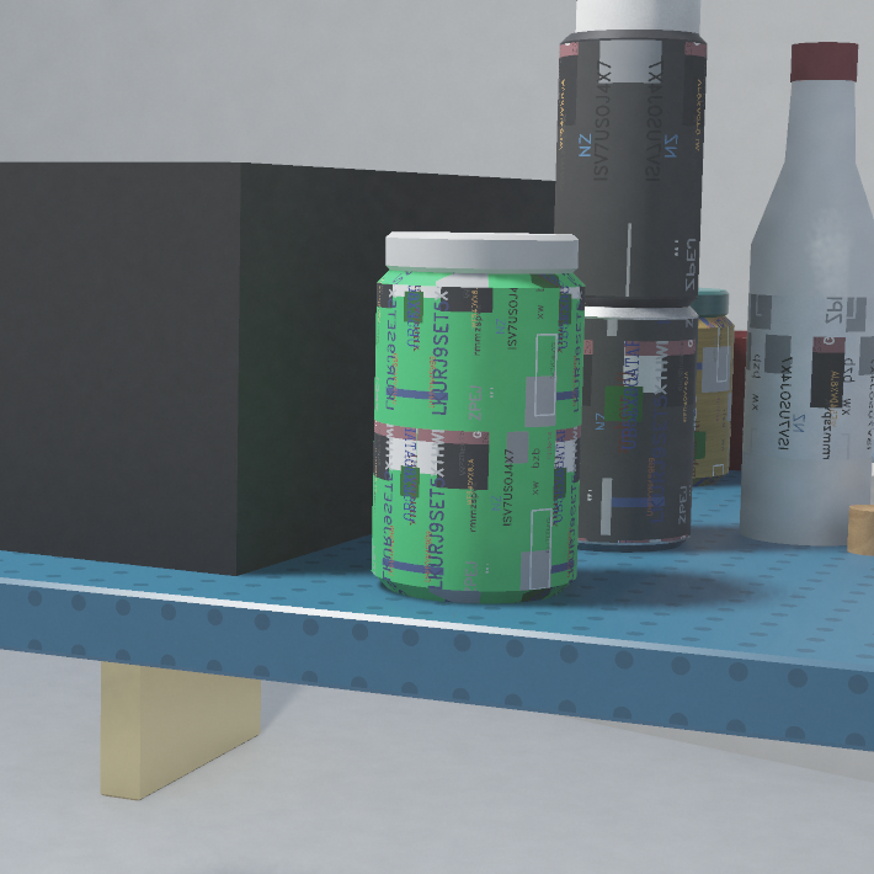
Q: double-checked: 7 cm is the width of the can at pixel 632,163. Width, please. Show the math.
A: Real size ≈ 7.0 cm (from the question)
There's nothing to calculate: the width is 7.0 cm.
